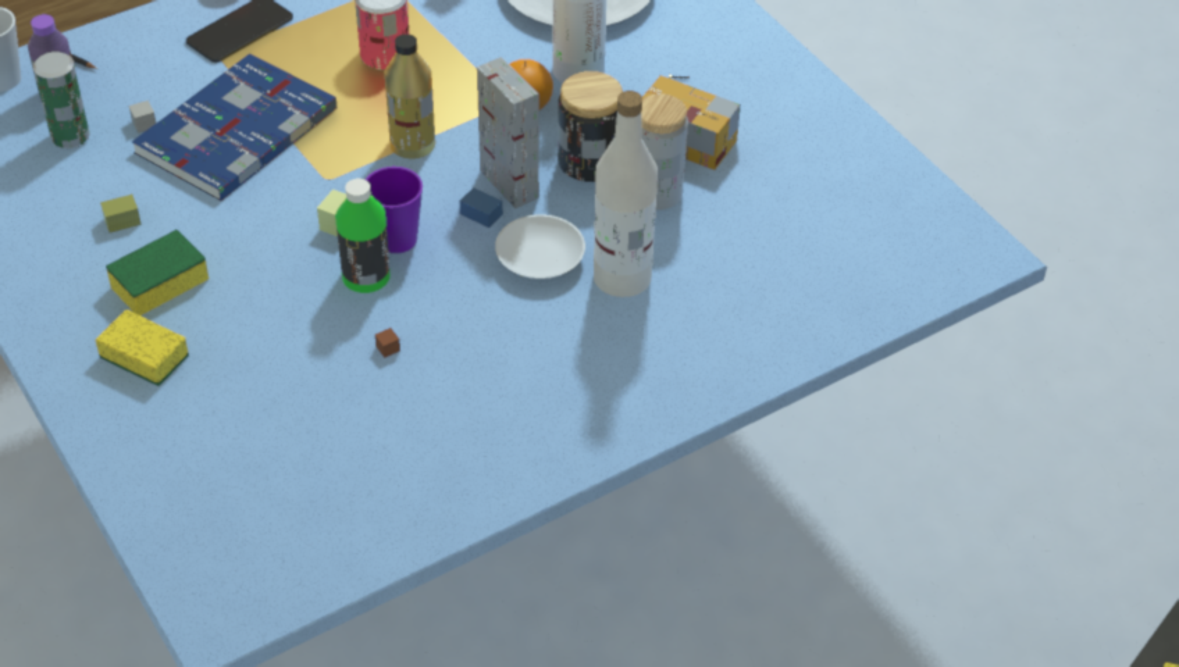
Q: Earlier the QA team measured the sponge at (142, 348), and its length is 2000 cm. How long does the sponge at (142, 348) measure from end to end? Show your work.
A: 2000 cm can't be right, so I'll go by the picture.
Distance from the camera ≈ 236.9 cm
Edges: (104, 329), (178, 365)
Size in the image = √((178 − 104)² + (365 − 329)²) = 82 px
Focal length ≈ 1920 px
Actual size = distance from the camera × size in the image / focal length = 236.9 × 82 / 1920 = 10.1 cm
